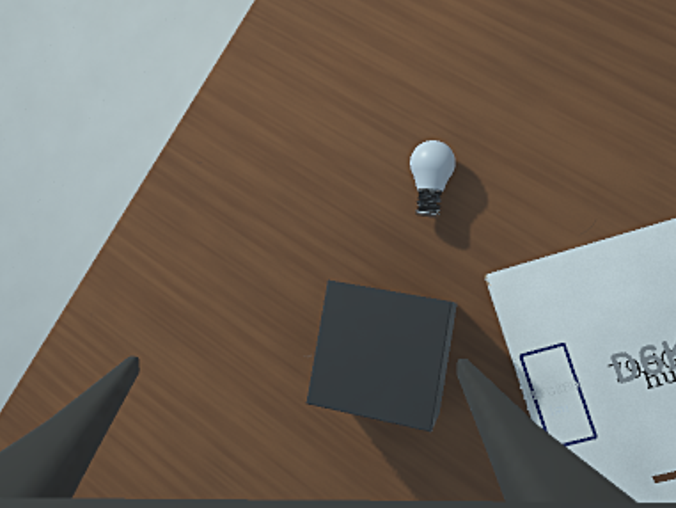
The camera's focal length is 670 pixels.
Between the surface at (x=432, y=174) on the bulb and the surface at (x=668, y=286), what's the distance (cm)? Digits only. 11
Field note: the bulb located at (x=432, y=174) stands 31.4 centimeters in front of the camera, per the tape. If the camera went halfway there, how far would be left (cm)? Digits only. 15.7
